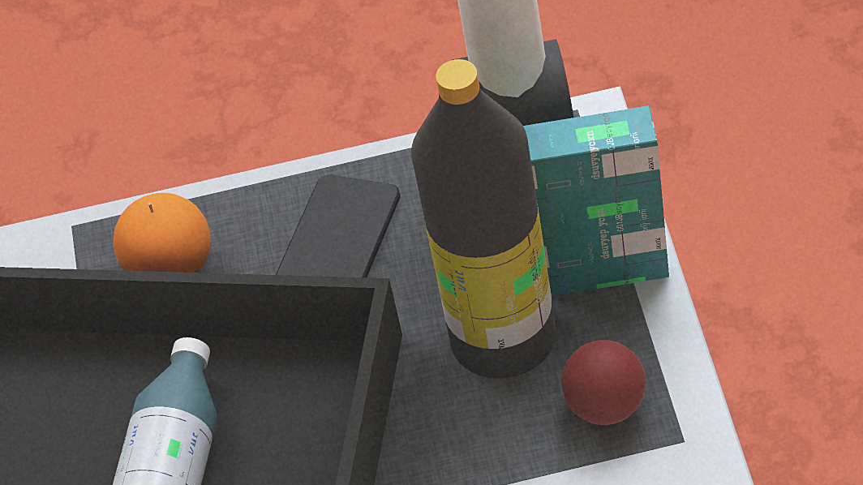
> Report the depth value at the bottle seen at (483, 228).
179 cm
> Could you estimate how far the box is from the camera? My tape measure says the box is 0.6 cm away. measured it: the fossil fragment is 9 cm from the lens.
That 0.6 cm doesn't fit this picture. I'd estimate 190 cm.
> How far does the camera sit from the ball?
185 cm
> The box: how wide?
10 cm
